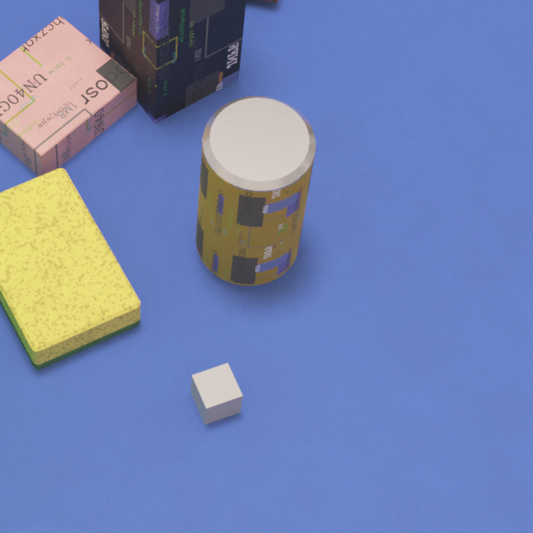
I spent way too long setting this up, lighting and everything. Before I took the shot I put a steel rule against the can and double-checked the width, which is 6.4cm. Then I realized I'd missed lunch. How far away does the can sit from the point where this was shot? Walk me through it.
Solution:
Real size: about 6.4 cm (from the question)
Edge pixels: (199, 187), (307, 194)
Size in the image = sqrt((307 - 199)^2 + (194 - 187)^2) = 108 px
Focal length: about 1740 px
Distance = focal length * real size / size in the image = 1740 * 6.4 / 108 = 103.1 cm
